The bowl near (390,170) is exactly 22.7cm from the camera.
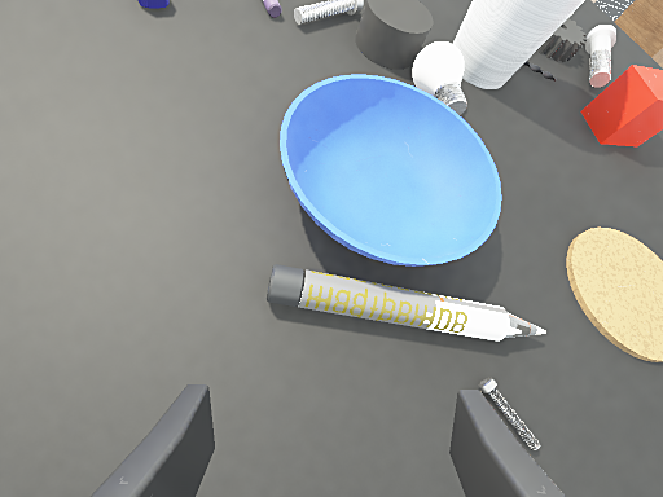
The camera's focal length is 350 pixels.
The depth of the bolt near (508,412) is 17.3cm.
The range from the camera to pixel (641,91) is 27.9cm.
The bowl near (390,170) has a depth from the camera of 22.7cm.
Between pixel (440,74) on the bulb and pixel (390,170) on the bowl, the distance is 8.4cm.
